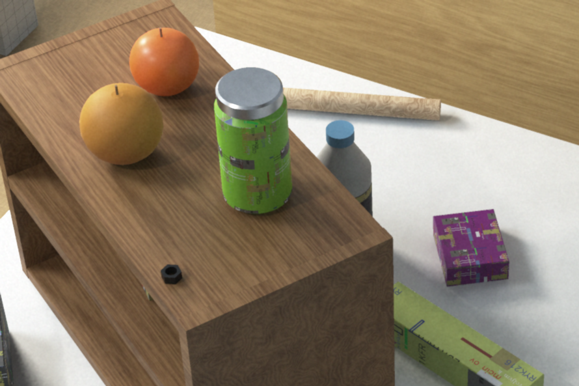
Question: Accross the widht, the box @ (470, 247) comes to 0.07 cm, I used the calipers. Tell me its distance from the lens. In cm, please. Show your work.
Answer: 0.07 cm can't be right, so I'll go by the picture.
True span ≈ 7.3 cm
Opposite edges: (437, 251), (503, 243)
Apparent span = √((503 - 437)² + (251 - 243)²) = 66 px
Focal length ≈ 1840 px
Depth = focal length · true span / apparent span = 1840 · 7.3 / 66 = 203.5 cm
